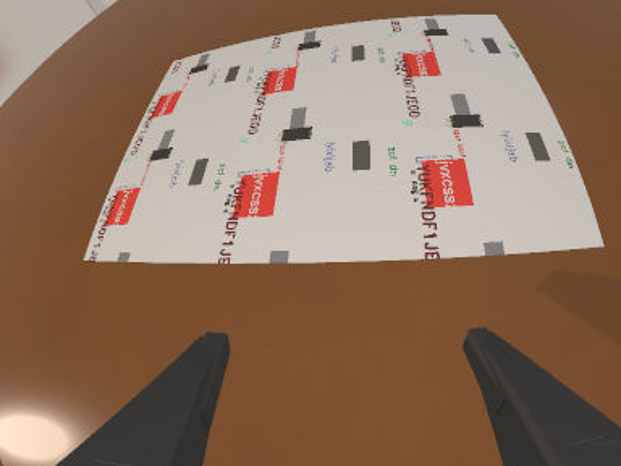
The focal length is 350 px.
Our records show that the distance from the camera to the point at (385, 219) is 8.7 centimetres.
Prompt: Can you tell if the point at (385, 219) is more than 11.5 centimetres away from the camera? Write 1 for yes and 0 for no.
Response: 0

